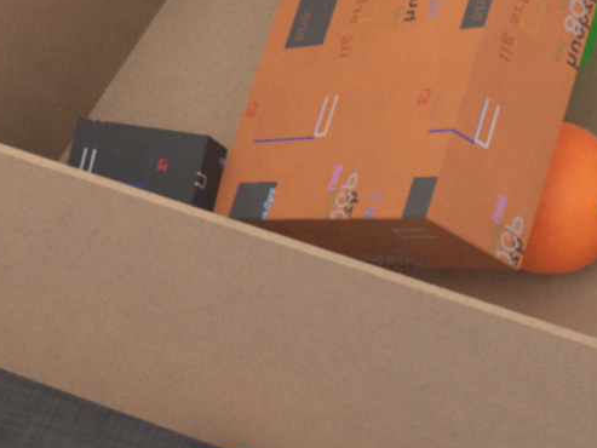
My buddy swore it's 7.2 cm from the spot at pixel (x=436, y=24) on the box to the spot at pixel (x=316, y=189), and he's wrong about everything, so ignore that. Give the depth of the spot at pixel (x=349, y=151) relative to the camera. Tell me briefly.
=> 96.9 cm from the camera.
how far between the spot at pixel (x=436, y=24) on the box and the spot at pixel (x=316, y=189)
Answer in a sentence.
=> That's roughly 9.4 cm.
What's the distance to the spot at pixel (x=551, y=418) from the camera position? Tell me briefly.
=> Depth: 87.4 cm.
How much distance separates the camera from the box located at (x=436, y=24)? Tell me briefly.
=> Roughly 95.8 cm.
